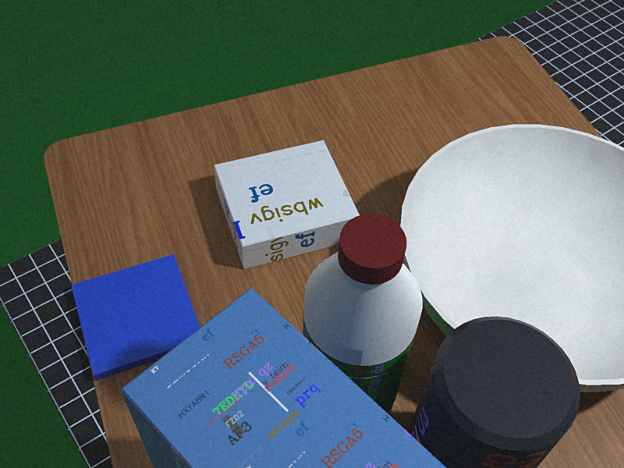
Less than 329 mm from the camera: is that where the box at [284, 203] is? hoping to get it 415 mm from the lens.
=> No
